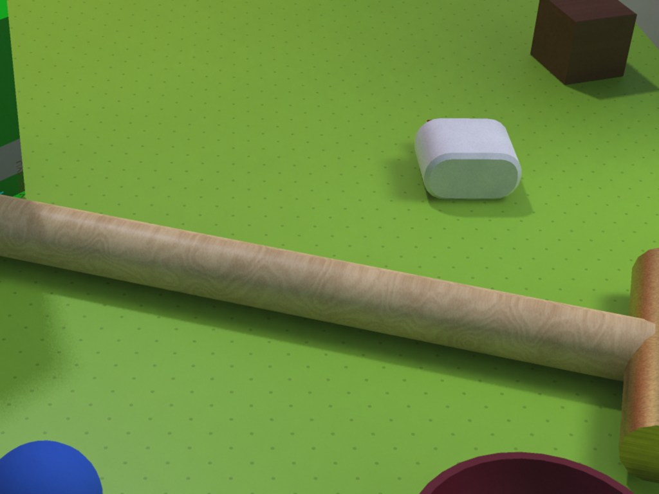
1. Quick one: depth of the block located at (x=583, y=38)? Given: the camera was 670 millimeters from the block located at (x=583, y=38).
670 millimeters.
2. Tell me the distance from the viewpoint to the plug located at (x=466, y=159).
Roughly 568 millimeters.
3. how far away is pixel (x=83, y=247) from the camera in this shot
Roughly 502 millimeters.
